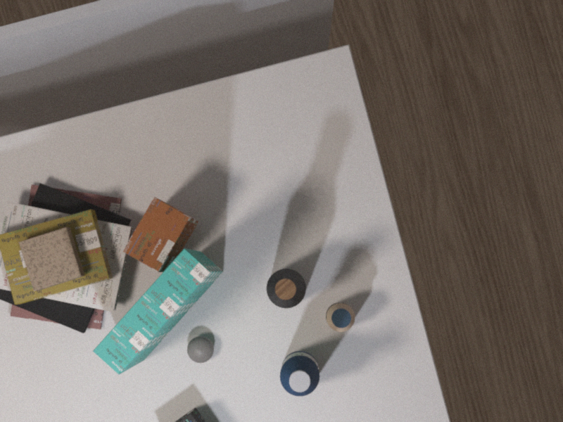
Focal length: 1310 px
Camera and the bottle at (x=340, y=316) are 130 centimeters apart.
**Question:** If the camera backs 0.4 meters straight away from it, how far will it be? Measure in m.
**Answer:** 1.7

